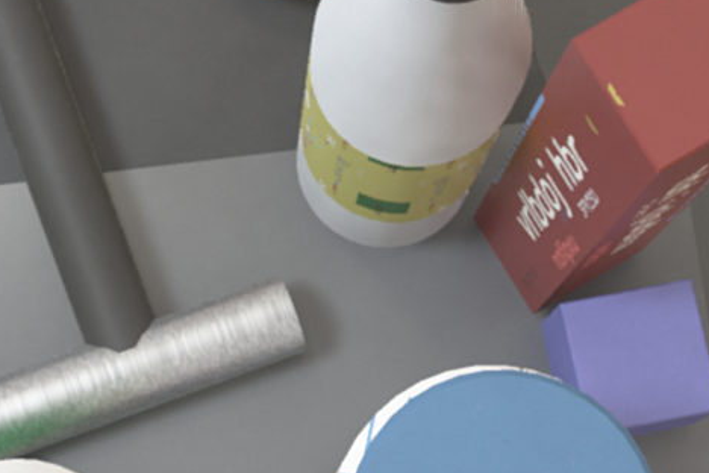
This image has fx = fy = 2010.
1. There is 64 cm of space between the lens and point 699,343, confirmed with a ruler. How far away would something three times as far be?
192 cm
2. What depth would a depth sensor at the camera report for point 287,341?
65 cm
